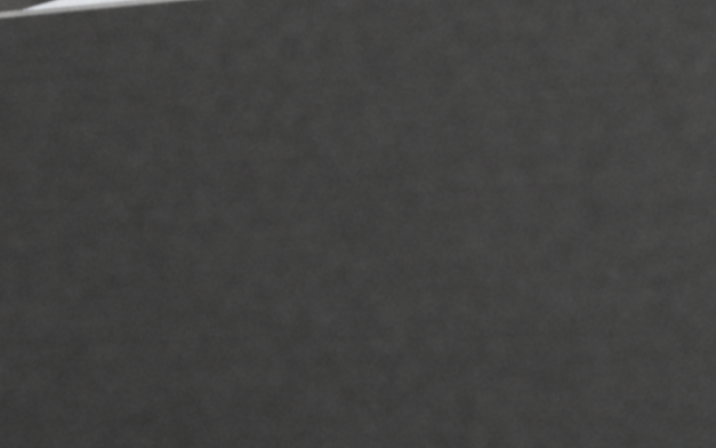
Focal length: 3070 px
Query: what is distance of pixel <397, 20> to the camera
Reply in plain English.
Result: Measured from the camera, pixel <397, 20> is 0.369 m away.
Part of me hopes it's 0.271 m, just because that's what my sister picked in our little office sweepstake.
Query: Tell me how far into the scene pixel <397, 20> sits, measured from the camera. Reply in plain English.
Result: Along the camera's viewing axis, pixel <397, 20> is 0.369 m out.
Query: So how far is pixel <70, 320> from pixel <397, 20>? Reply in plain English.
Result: As the crow flies, pixel <70, 320> to pixel <397, 20> is 0.069 m.
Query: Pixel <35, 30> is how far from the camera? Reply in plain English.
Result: Pixel <35, 30> sits 0.402 m from the camera.
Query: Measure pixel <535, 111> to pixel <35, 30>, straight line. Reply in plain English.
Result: The 3D distance between pixel <535, 111> and pixel <35, 30> comes to 0.076 m.
